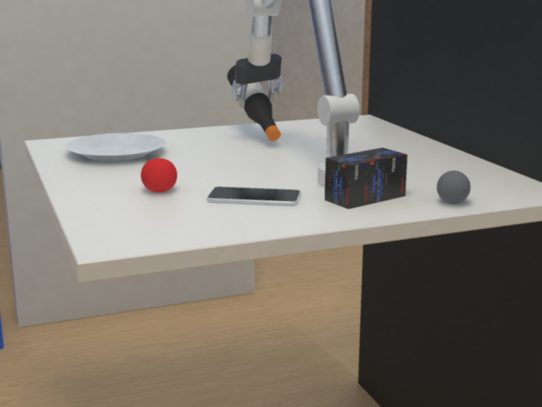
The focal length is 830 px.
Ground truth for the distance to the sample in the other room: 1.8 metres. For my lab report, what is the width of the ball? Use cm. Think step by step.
Distance ~ 140.2 cm
Endpoints: (436, 187), (470, 187)
Apparent span = 470 - 436 = 34 px
Physical span = distance * apparent span / focal length = 140.2 * 34 / 830 = 5.7 cm
